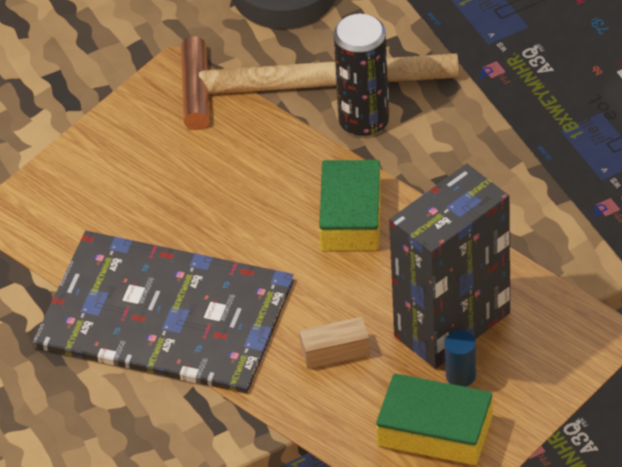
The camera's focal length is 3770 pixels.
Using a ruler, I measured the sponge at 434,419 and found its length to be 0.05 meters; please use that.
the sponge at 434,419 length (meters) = 0.05
